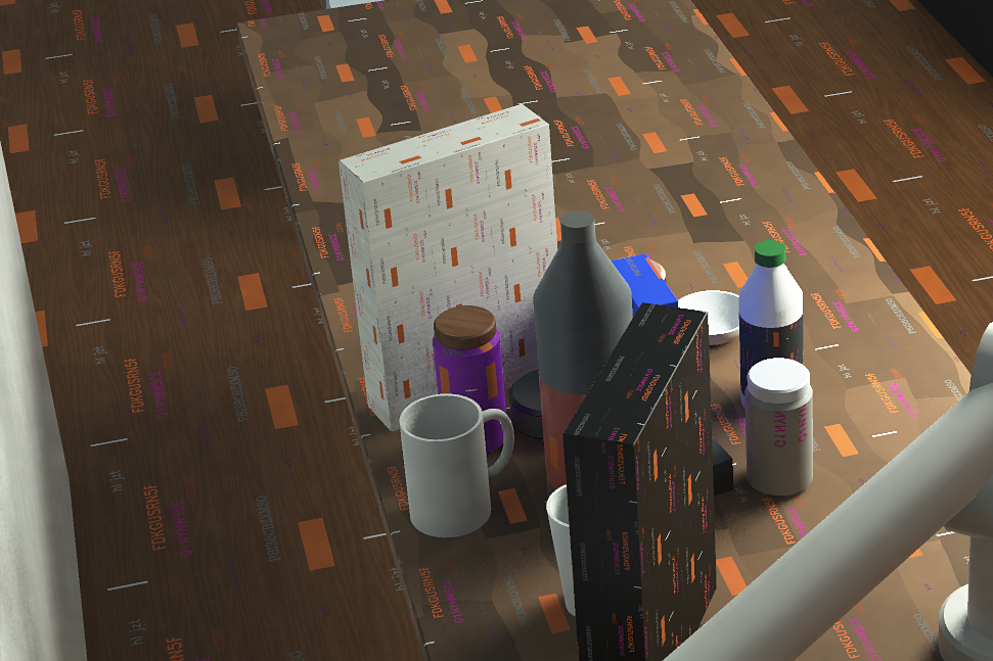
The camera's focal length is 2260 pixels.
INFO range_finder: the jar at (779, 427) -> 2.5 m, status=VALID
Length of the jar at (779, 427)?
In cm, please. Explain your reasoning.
Depth ≈ 250.0 cm (from the question)
Opposite edges: (778, 358), (778, 496)
Apparent size = 496 - 358 = 138 px
True size = depth · apparent size / focal length = 250.0 · 138 / 2260 = 15.3 cm
